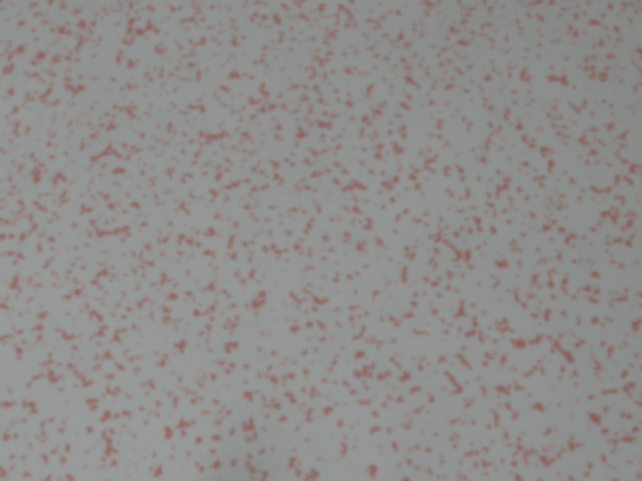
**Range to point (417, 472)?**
About 225 mm.

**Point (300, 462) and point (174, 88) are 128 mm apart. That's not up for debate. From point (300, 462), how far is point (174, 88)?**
128 mm.

